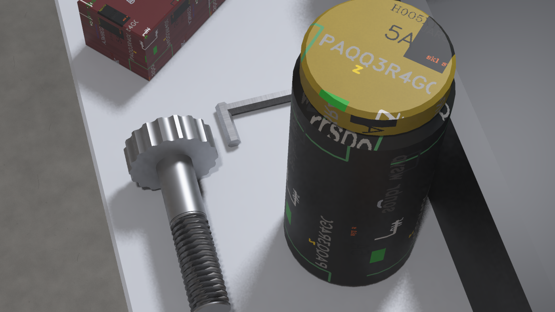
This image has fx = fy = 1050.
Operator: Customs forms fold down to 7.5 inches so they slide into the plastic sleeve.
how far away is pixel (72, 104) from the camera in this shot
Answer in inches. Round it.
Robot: Approximately 55 inches.
